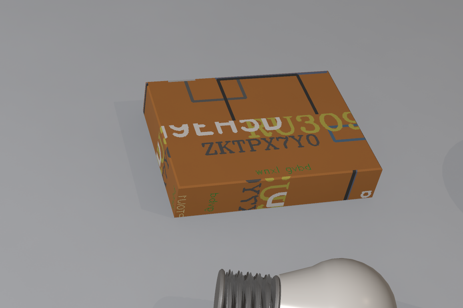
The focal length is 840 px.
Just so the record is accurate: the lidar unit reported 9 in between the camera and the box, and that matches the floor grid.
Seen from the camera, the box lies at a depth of 9 in.
